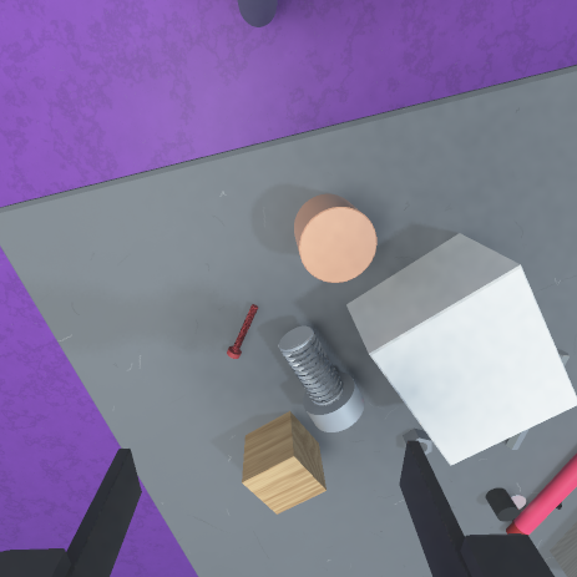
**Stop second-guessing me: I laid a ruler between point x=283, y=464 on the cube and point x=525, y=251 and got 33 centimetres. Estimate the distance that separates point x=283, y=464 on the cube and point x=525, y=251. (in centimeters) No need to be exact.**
Based on your figure, 33 centimetres.

